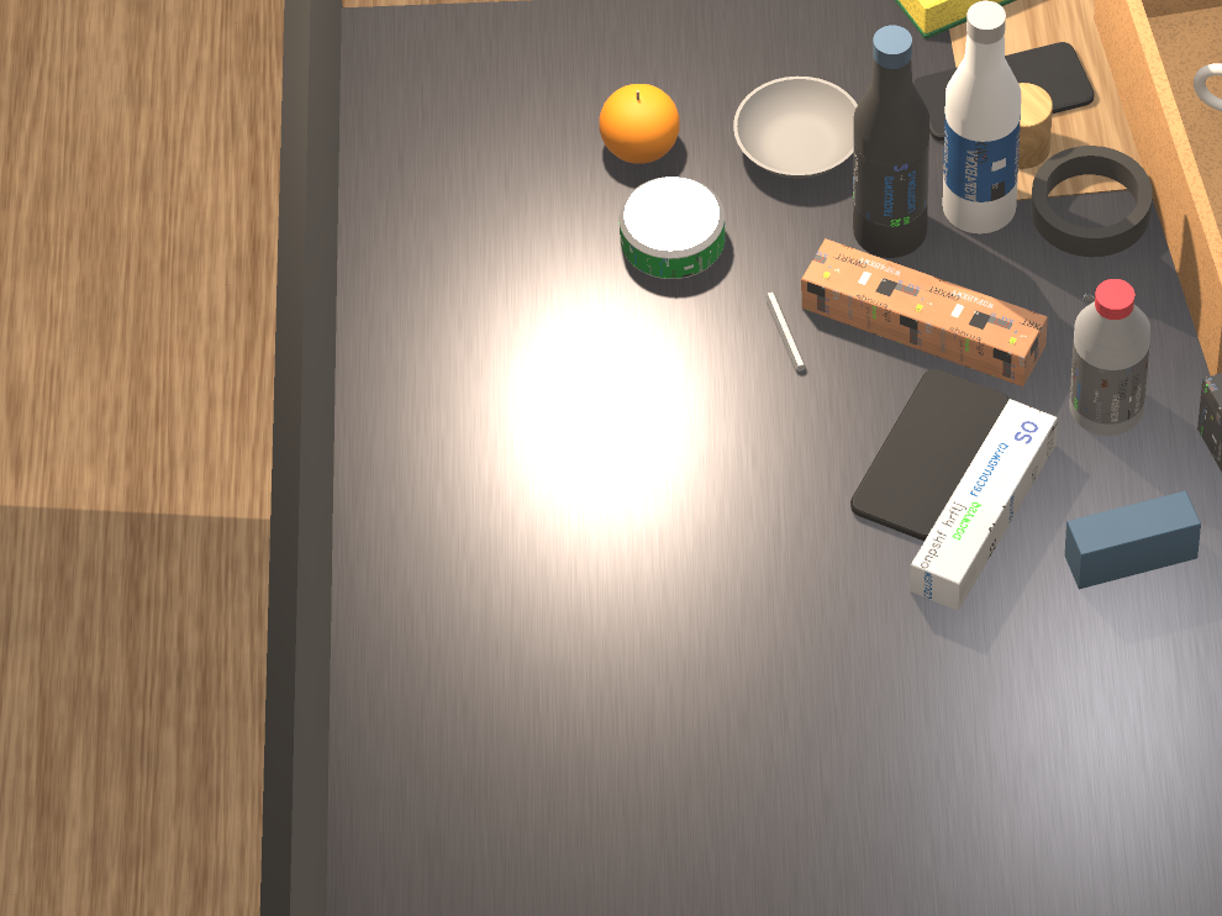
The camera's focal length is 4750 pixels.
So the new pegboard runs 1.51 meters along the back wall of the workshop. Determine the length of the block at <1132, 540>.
0.11 meters
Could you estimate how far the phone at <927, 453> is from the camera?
3.71 meters
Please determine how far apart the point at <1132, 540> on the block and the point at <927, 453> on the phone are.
0.19 meters
